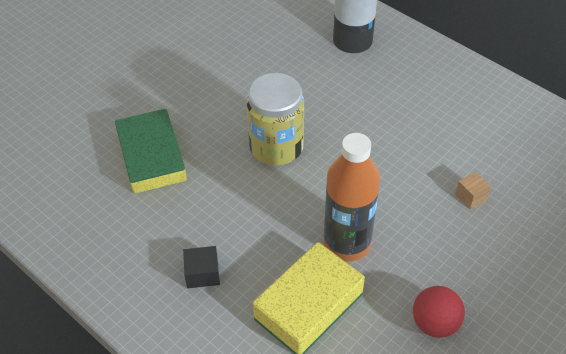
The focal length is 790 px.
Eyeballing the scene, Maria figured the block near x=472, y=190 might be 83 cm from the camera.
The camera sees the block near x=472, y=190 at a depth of 97.9 cm.
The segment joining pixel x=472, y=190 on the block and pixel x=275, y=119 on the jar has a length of 25.9 cm.
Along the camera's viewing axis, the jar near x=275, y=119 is 97.2 cm out.
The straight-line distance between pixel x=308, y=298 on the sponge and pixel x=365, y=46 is 45.3 cm.
